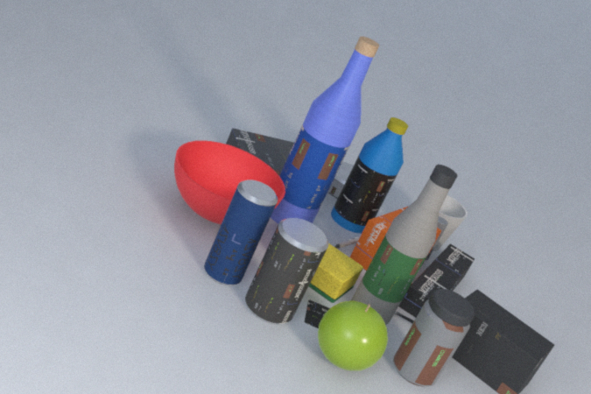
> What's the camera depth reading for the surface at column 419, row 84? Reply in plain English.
The range from the camera to the surface at column 419, row 84 is 2.163 metres.
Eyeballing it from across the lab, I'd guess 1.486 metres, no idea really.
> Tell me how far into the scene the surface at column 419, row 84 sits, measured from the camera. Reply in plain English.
Measured from the camera, the surface at column 419, row 84 is 2.163 metres away.
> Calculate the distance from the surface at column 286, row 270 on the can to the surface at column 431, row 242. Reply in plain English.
As the crow flies, the surface at column 286, row 270 on the can to the surface at column 431, row 242 is 0.203 metres.
